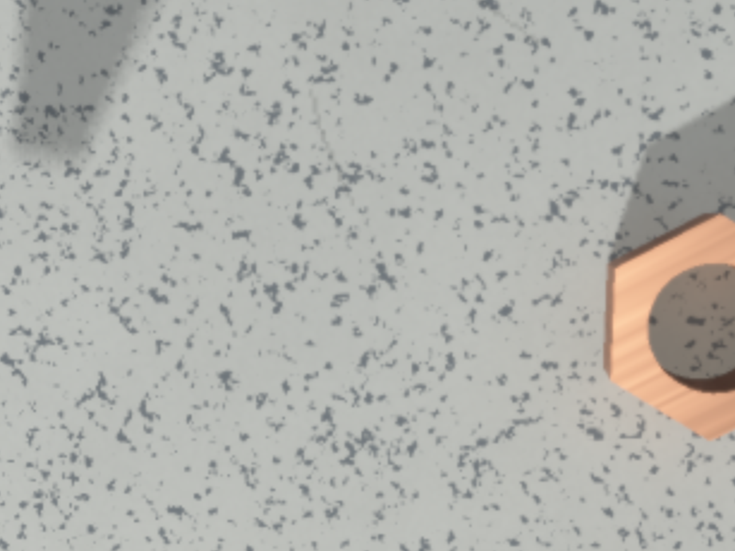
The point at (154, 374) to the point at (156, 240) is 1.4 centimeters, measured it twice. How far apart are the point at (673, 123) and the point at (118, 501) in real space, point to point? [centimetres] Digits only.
6.8
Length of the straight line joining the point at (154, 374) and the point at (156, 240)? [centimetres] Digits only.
1.4
